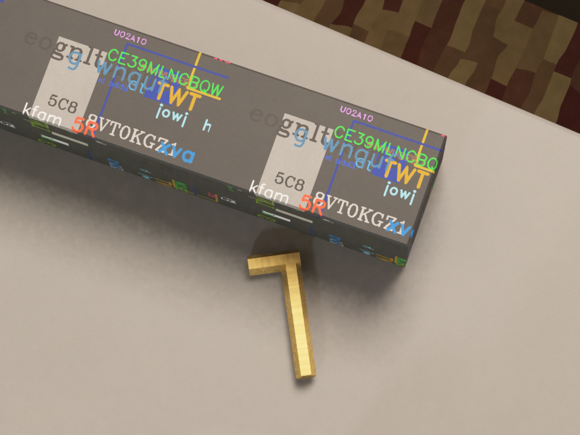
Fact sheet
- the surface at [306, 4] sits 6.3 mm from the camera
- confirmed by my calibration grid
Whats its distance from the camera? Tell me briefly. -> I think there's been a mix-up: it looks like 1891 mm, not 6.3 mm.
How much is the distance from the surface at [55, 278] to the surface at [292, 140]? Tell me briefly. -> approx 106 mm
